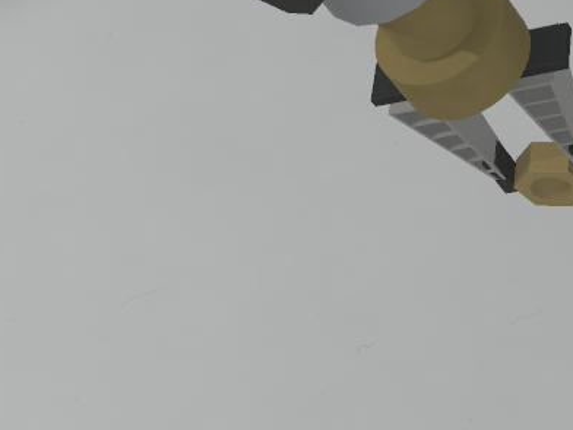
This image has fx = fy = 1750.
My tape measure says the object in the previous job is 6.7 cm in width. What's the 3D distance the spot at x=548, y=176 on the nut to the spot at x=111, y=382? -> approximately 33 cm
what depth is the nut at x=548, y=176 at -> approximately 83.5 cm
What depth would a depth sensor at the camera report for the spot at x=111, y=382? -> approximately 104.1 cm
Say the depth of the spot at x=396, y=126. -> approximately 109.5 cm
